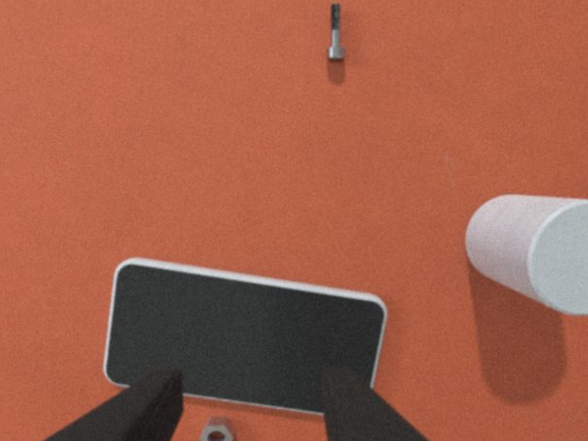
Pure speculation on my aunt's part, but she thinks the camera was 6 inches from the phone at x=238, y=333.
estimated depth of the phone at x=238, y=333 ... 8 inches.
